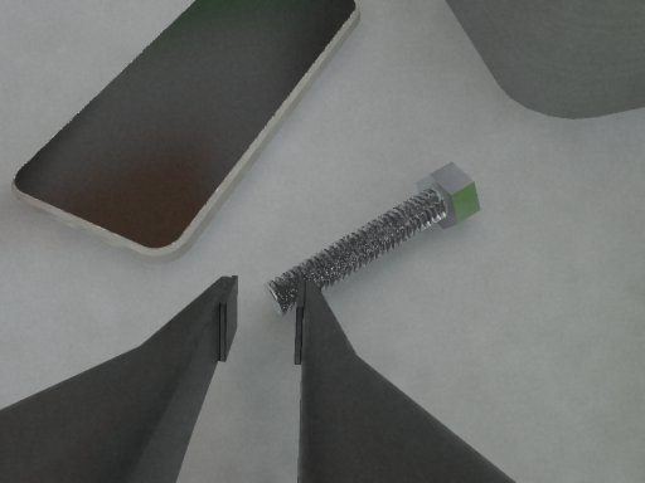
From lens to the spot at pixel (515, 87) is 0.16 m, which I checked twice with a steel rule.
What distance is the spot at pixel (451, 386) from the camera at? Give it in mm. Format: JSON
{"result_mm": 116}
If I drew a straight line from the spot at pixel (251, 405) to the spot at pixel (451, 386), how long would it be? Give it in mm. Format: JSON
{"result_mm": 42}
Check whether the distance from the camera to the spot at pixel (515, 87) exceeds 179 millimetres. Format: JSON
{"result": false}
